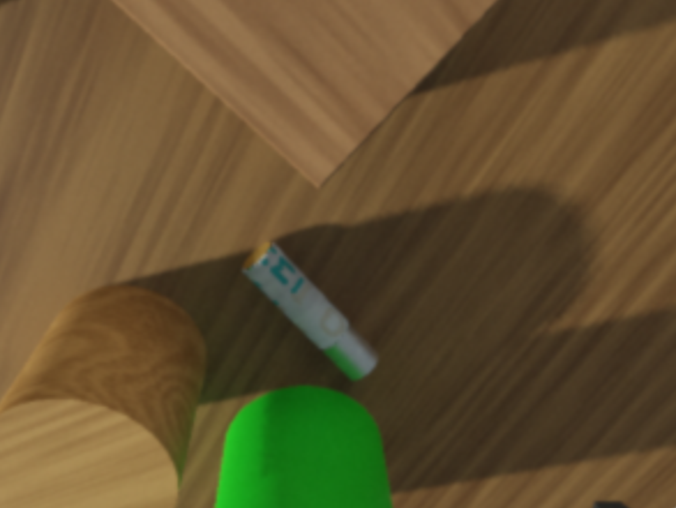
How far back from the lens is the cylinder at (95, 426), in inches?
5.2
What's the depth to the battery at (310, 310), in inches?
6.8
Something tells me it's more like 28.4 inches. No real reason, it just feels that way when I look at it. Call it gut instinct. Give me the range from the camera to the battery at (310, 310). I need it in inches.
6.8
